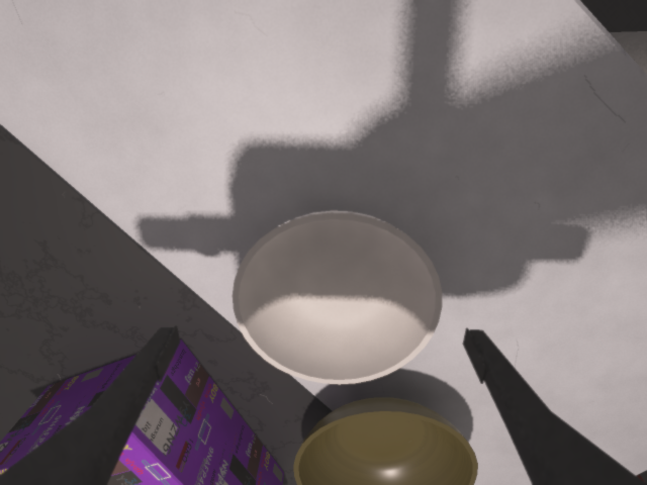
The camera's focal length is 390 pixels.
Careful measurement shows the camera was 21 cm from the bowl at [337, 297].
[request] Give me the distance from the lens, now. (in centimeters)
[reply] 21 cm
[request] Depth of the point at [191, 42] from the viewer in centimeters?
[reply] 16 cm
